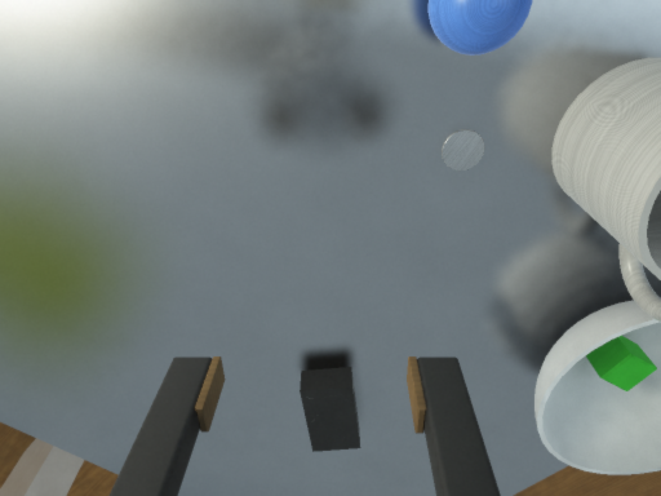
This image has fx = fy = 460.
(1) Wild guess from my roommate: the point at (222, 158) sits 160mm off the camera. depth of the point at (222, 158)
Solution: 238mm.
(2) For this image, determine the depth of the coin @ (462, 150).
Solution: 233mm.
